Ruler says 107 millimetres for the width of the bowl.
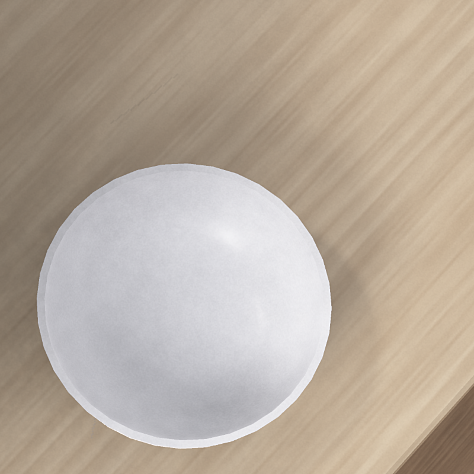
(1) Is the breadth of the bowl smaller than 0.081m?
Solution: No.
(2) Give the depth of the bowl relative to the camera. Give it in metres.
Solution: 0.94m.
